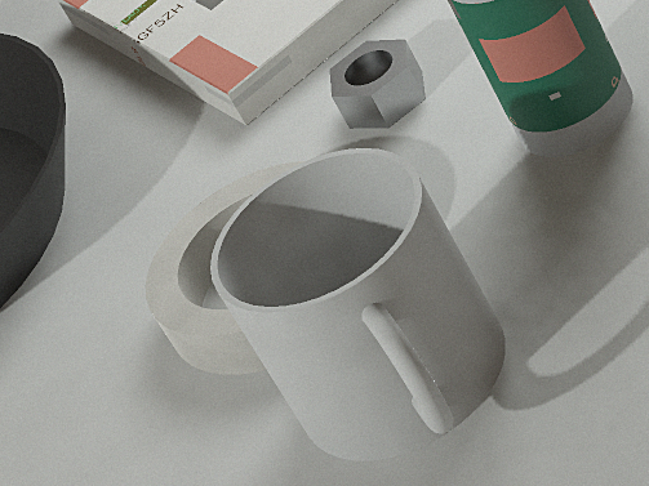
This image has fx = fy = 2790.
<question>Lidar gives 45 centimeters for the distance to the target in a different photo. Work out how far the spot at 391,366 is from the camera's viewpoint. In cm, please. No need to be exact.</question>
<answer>I'd estimate 109 centimeters.</answer>
